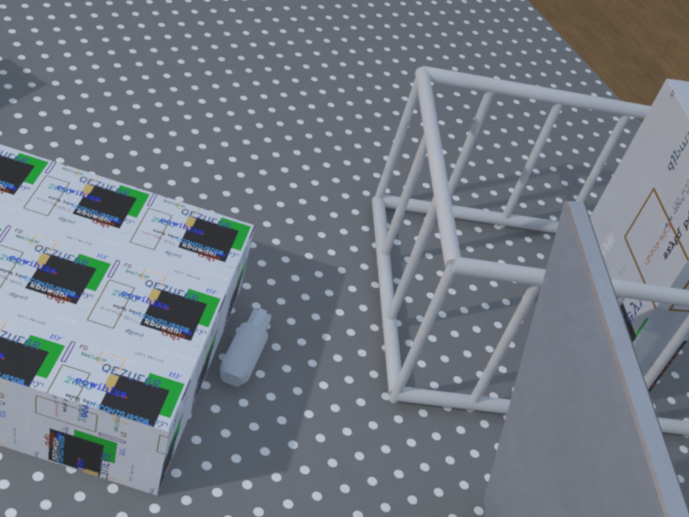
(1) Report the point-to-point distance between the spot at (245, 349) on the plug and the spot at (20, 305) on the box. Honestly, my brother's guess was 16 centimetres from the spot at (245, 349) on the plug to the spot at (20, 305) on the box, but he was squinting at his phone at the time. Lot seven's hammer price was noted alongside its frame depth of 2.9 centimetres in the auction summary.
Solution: approx 13.4 centimetres
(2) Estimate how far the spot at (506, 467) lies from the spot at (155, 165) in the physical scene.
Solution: About 33.5 centimetres apart.
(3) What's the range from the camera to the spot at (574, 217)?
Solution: Approximately 38.8 centimetres.
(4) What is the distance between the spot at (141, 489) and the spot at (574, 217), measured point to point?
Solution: That's roughly 26.6 centimetres.
